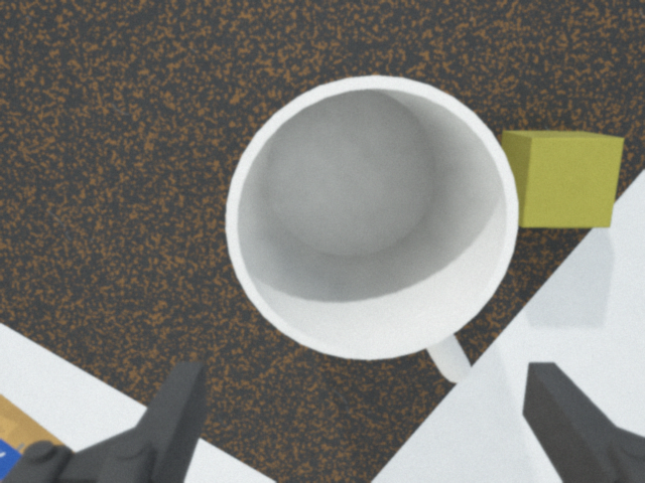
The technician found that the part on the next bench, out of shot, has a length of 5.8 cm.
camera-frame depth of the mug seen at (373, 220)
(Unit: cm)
around 24.6 cm
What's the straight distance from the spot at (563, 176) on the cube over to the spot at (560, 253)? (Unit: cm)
around 5.8 cm
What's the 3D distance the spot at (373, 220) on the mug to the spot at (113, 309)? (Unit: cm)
around 13.2 cm
